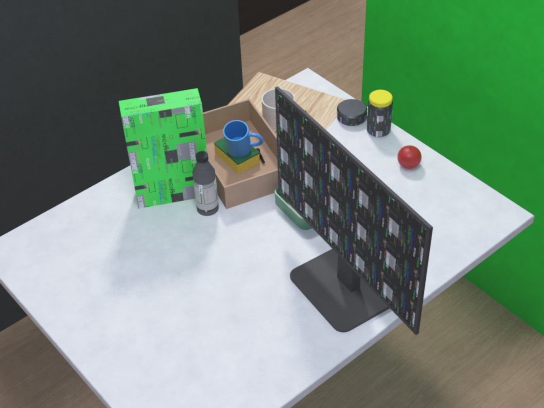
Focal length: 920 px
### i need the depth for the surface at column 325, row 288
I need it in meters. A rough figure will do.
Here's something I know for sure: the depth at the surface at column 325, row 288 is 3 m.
3

